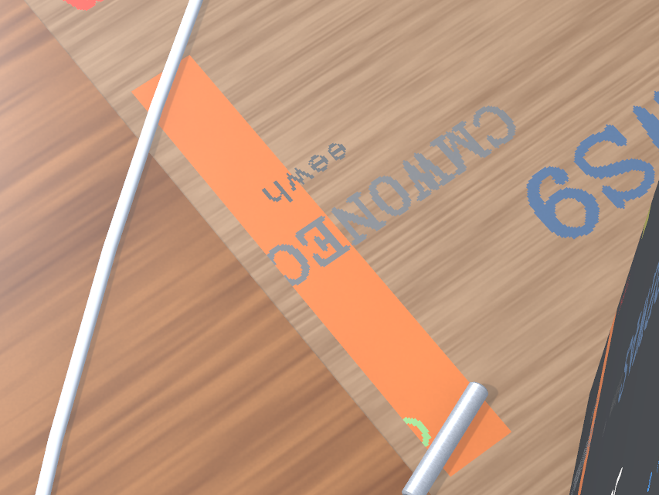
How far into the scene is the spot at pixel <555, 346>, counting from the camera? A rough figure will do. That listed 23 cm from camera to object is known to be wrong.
47 cm
